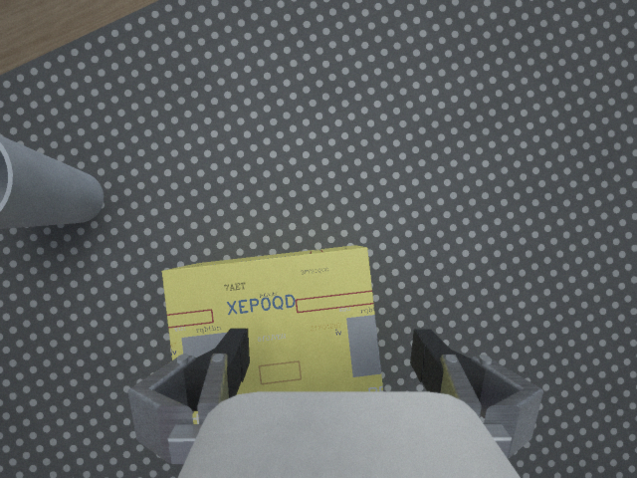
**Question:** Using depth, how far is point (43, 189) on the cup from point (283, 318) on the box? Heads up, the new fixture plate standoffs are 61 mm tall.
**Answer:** 200 mm.

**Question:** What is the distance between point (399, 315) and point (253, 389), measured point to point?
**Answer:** 150 mm.

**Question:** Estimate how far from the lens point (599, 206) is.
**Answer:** 261 mm.

